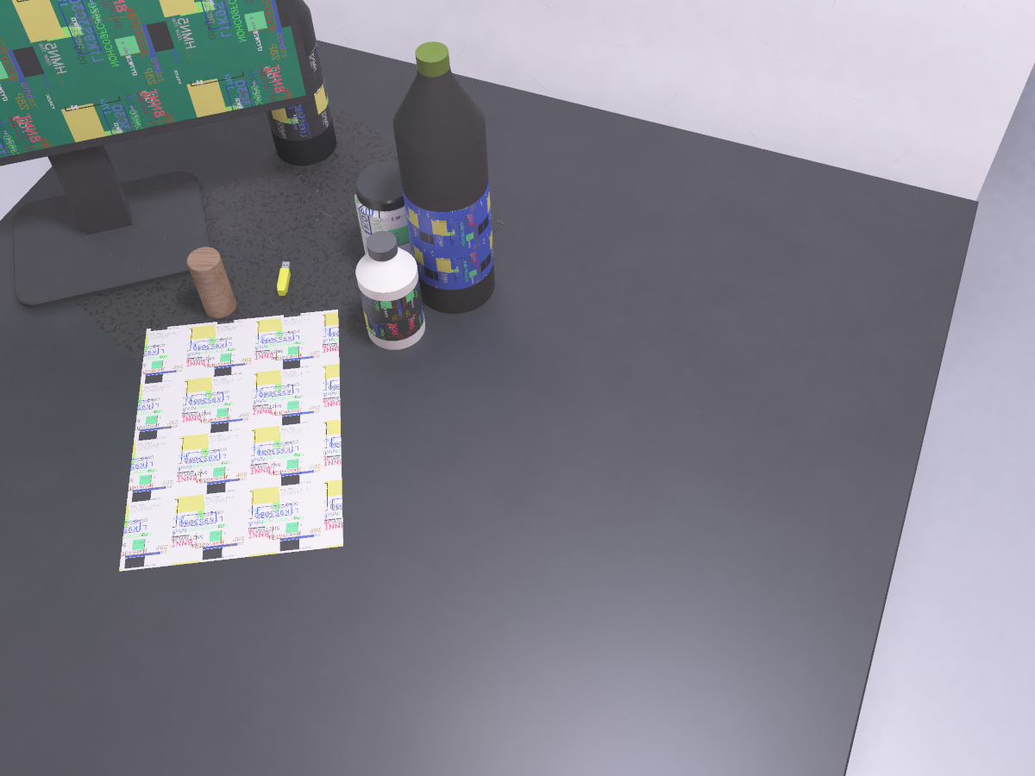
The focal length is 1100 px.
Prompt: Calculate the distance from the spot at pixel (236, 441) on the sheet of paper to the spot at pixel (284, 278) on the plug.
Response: About 212 mm

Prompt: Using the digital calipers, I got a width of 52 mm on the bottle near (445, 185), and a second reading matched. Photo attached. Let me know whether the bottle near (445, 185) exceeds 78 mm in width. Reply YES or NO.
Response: NO

